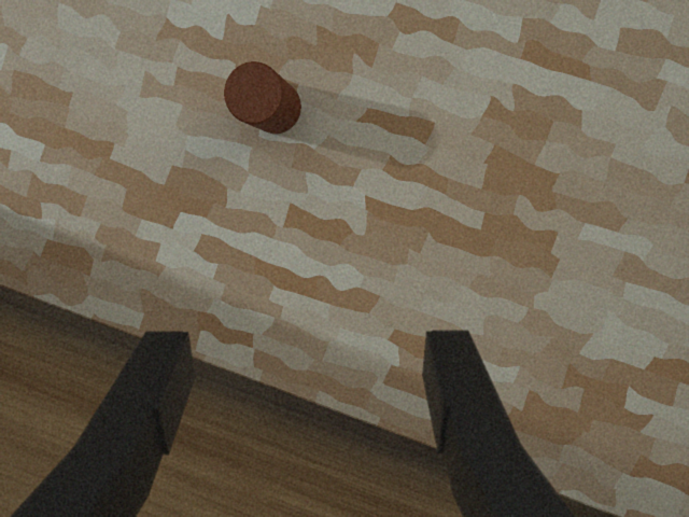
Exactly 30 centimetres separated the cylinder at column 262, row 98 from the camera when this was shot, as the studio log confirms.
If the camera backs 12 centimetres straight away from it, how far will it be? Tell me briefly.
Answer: That comes to 42 centimetres.
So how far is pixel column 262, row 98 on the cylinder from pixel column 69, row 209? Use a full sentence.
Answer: Measured in 3D, the distance from pixel column 262, row 98 on the cylinder to pixel column 69, row 209 is 17 centimetres.
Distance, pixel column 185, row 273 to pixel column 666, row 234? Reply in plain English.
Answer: Straight-line distance, pixel column 185, row 273 to pixel column 666, row 234: 31 centimetres.
